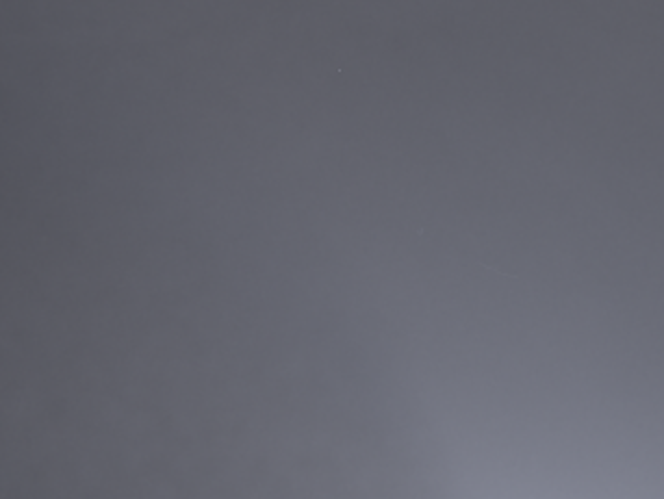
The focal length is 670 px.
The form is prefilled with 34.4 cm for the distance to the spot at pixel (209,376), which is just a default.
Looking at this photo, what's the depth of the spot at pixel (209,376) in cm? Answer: I'd estimate 14.3 cm.
